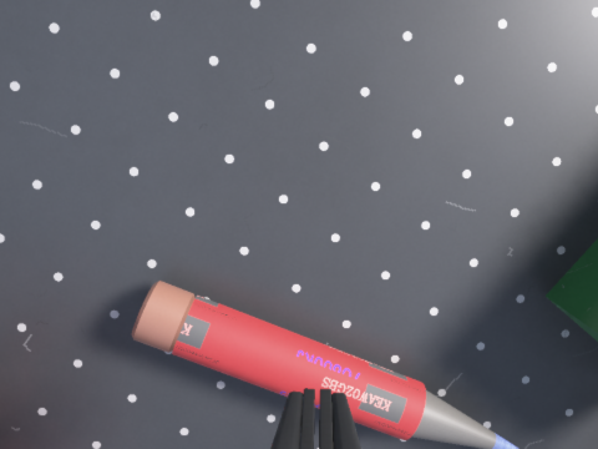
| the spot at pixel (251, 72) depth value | 16.2 cm |
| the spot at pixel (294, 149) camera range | 16.7 cm |
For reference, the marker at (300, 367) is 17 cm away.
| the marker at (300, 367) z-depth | 17 cm |
